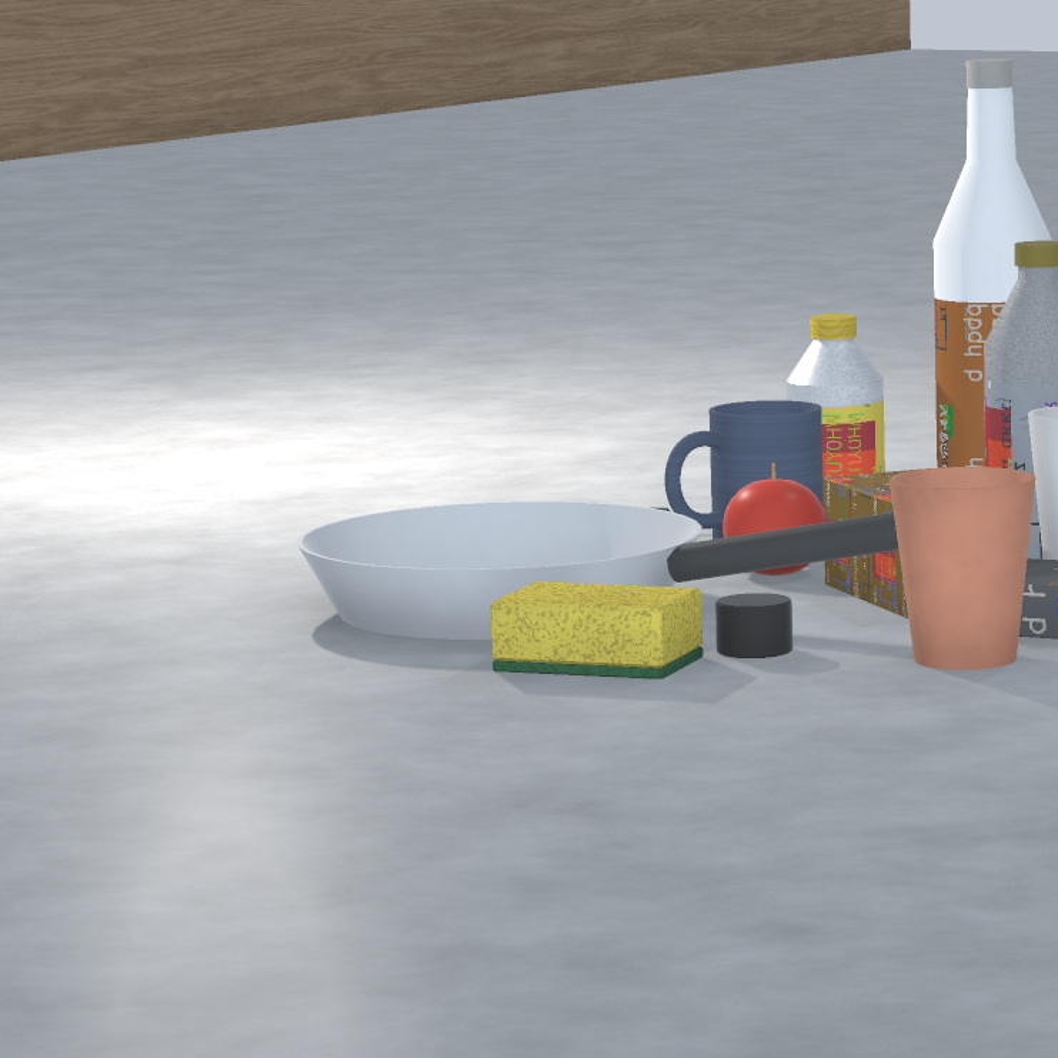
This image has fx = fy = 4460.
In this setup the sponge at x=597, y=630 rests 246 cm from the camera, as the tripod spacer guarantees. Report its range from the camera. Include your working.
Depth ~ 246.0 cm (given)
Answer: 246.0 cm
